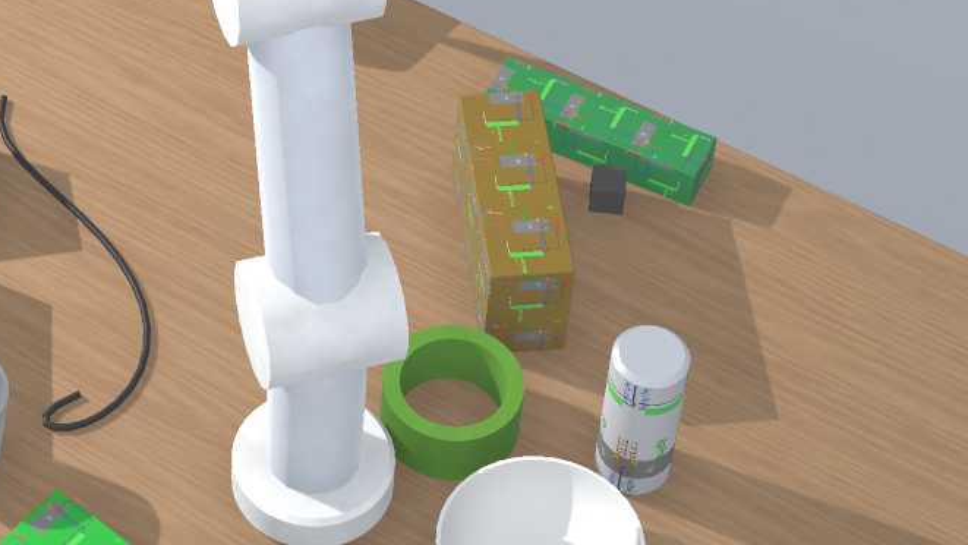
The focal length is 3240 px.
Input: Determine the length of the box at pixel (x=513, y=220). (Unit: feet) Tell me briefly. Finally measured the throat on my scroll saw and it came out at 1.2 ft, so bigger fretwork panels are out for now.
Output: It measures roughly 0.6 ft.
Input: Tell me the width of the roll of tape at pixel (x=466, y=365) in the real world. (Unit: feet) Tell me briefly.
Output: I'd estimate 0.3 ft.
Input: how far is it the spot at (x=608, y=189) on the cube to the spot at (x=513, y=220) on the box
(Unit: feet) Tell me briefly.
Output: About 0.4 ft, straight-line.
